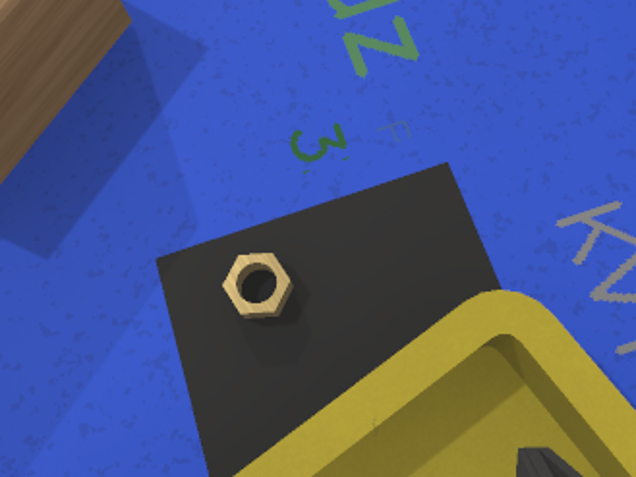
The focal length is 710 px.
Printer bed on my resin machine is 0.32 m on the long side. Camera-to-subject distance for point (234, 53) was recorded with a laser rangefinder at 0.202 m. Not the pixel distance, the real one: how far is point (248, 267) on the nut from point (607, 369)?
0.09 m
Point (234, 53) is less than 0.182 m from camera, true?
no
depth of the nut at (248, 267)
0.18 m from the camera.
